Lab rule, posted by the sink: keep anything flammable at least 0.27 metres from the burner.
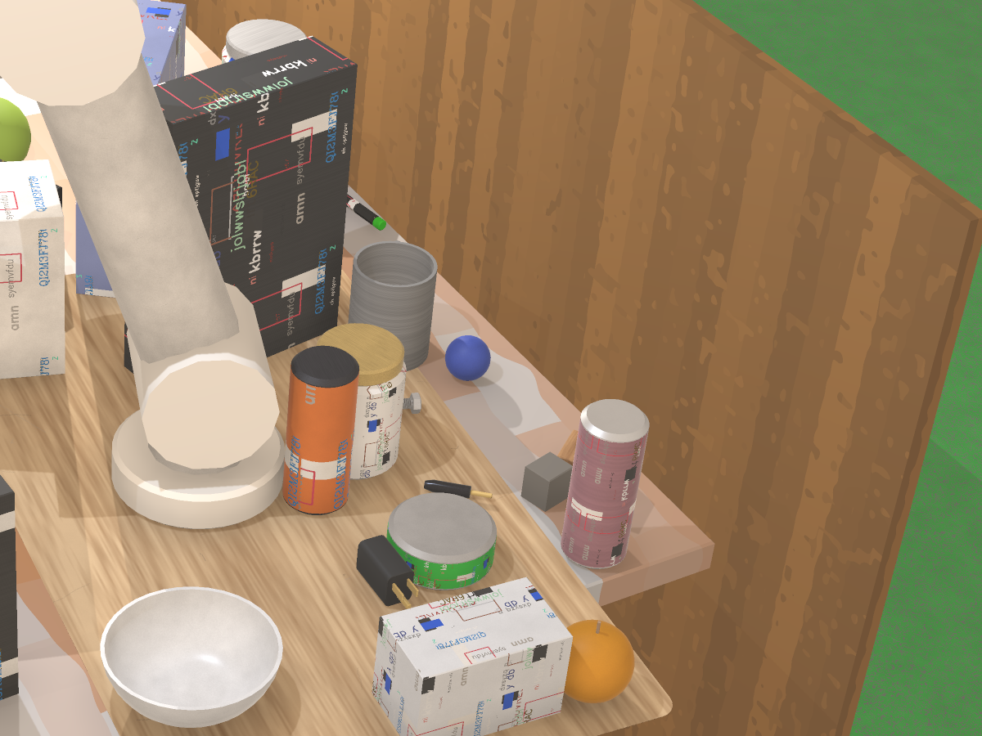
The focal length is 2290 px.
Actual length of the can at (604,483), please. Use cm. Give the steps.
Depth: about 177.7 cm
Endpoints: (590, 568), (618, 400)
Span in the image = sqrt((618 - 590)^2 + (568 - 400)^2) = 170 px
Actual span = depth * span in the image / focal length = 177.7 * 170 / 2290 = 13.2 cm
